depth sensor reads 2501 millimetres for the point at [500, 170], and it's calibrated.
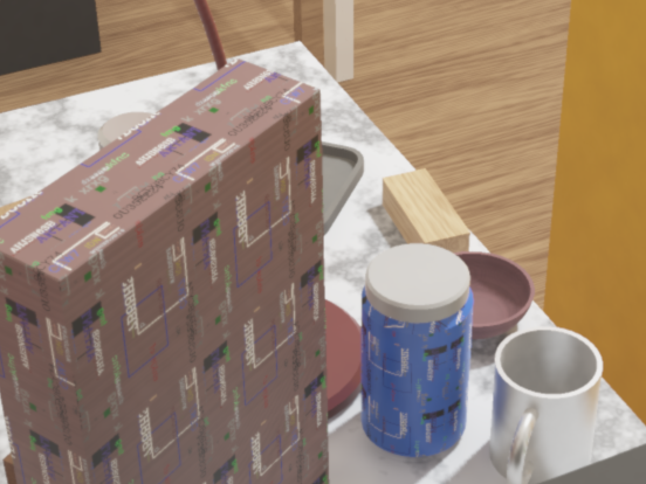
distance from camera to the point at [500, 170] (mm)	2501
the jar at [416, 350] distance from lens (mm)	874
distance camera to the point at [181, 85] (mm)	1273
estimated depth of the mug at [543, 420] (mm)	875
